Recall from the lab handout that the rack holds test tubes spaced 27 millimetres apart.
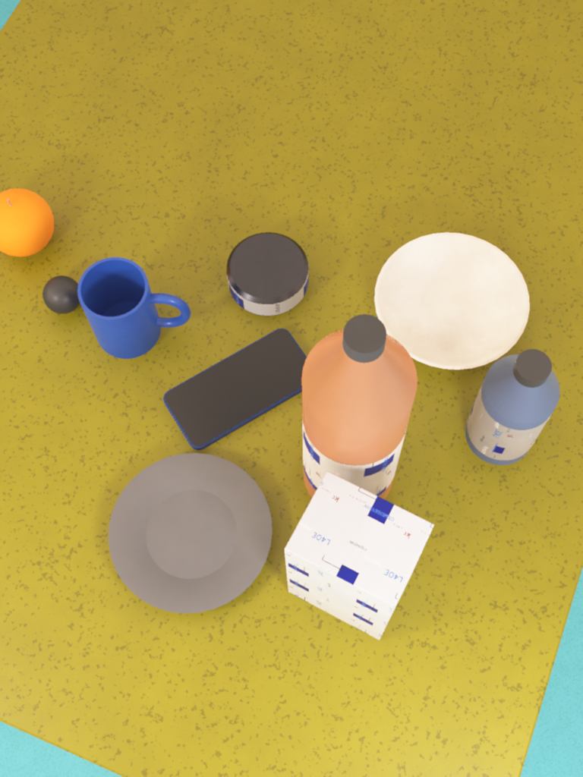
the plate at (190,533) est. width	154 millimetres
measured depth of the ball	1006 millimetres
